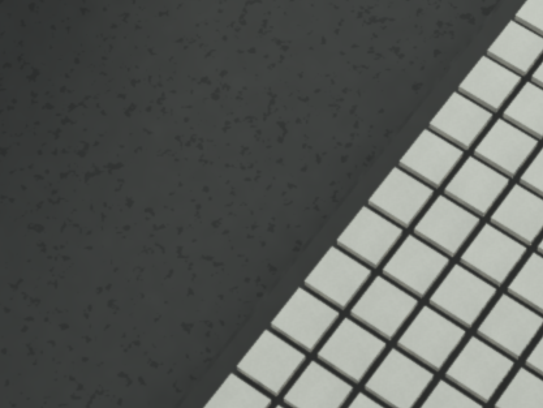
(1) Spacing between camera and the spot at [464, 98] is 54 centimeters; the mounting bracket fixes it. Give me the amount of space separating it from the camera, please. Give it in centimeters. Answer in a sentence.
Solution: Seen from the camera, the spot at [464, 98] lies at a depth of 54 centimeters.
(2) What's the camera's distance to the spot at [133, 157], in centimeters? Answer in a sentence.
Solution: The distance between the lens and the spot at [133, 157] is 54.9 centimeters.
